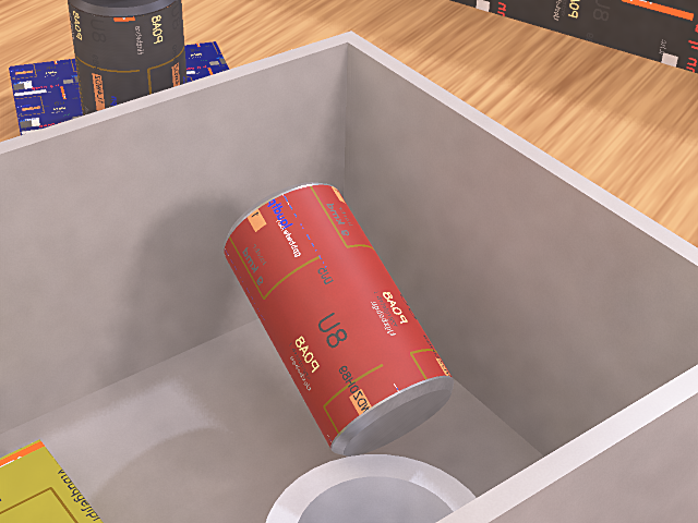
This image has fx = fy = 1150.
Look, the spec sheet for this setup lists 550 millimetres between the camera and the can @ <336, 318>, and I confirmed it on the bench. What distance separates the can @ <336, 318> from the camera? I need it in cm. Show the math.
Distance from the camera = 55.0 cm (your figure)
So the depth is 55.0 cm.
